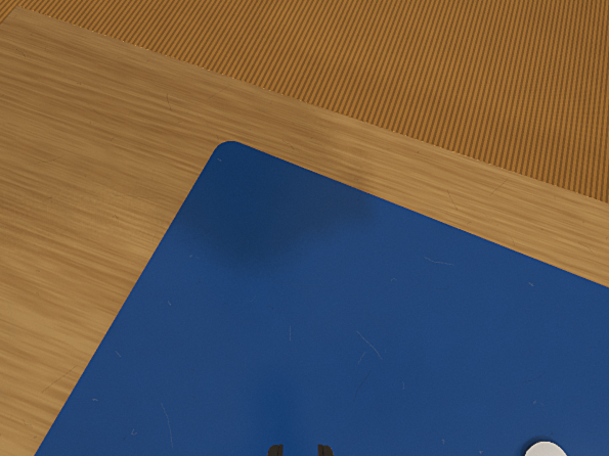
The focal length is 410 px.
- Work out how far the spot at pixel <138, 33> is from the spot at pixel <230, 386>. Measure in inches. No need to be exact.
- 54 inches
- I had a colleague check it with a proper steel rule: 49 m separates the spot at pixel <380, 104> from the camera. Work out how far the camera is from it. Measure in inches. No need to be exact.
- About 49 inches, going by the photo. Is 49 m a typo?
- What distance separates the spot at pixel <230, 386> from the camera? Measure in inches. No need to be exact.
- 8 inches
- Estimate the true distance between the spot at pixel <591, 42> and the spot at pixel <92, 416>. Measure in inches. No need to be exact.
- 70 inches
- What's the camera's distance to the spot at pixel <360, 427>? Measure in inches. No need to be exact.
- 8 inches
